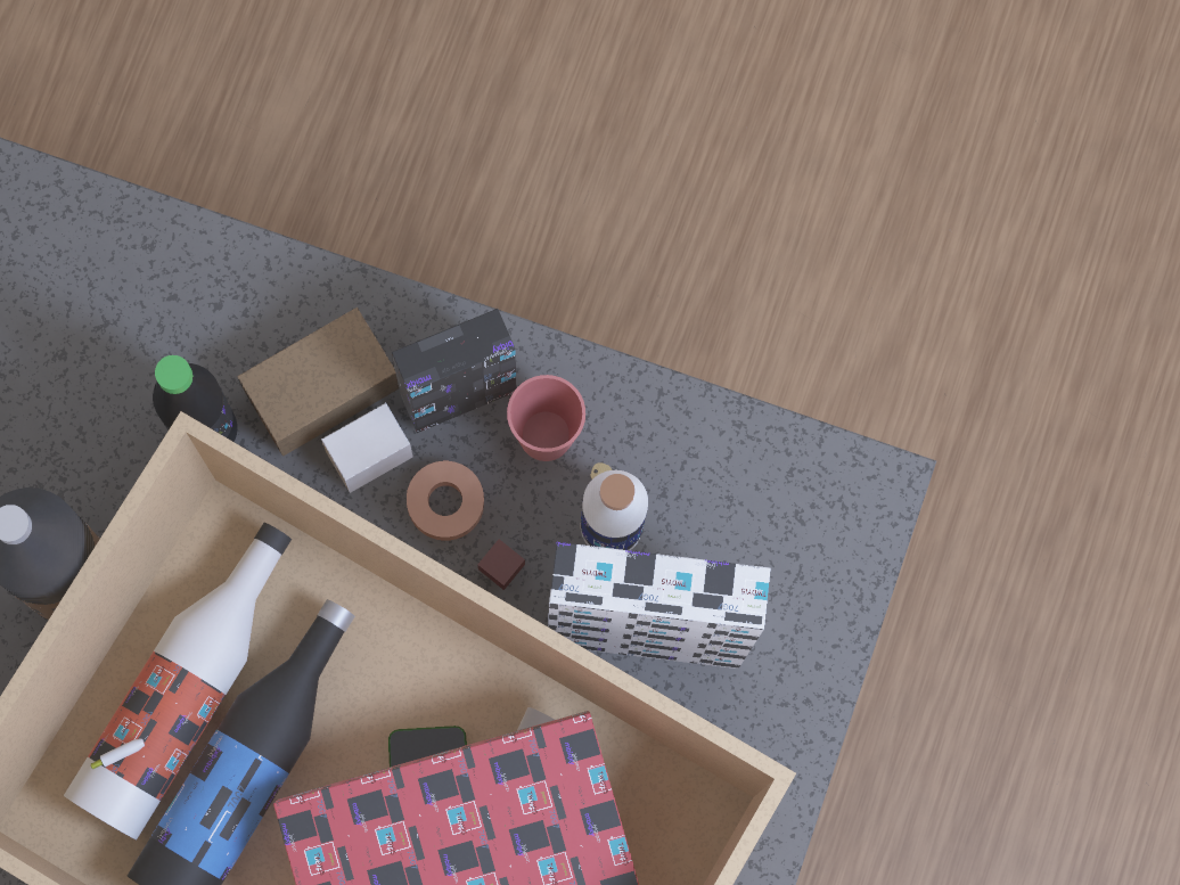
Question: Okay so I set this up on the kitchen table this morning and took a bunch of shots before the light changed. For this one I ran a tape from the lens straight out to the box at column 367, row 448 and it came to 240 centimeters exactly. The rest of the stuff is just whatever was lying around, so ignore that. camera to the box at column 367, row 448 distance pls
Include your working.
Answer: Depth = 240.0 cm (your figure)
There's nothing to calculate: the depth is 240.0 cm.
